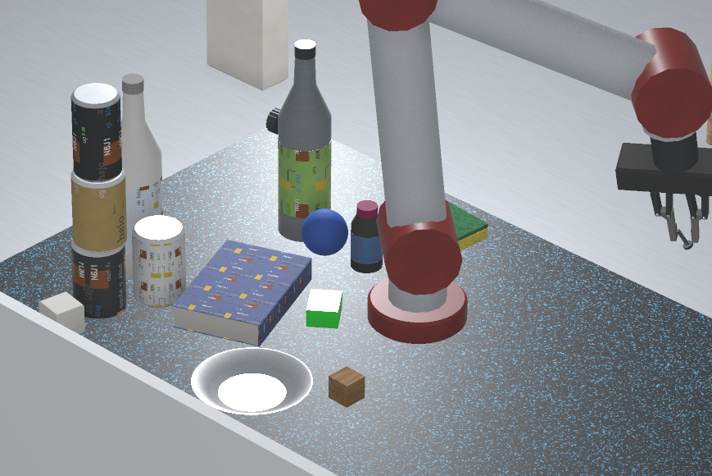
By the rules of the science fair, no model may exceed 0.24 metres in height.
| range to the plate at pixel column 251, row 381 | 4.8 metres |
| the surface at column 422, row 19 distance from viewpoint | 4.7 metres |
